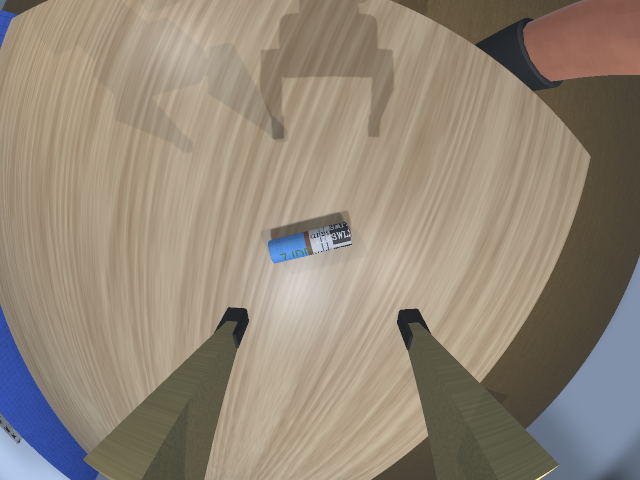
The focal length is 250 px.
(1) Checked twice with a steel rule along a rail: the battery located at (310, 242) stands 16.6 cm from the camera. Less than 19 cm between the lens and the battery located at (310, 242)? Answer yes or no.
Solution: yes
